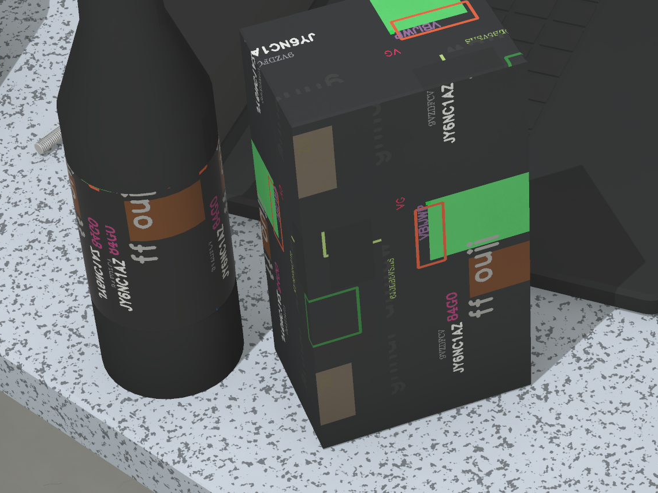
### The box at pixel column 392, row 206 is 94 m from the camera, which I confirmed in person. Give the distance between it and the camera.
About 94.2 cm, going by the photo. Is 94 m a typo?

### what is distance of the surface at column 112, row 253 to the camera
The depth is 99.1 cm.

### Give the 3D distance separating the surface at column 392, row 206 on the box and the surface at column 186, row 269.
Somewhere around 9.9 cm.

